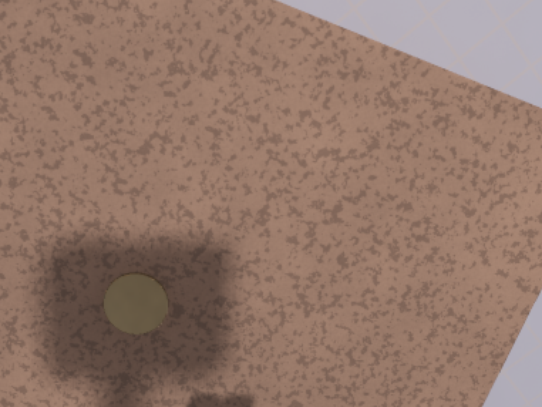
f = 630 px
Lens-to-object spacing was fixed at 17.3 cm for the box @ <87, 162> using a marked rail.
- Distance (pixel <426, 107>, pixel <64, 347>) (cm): 12.5
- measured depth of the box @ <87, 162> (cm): 17.3
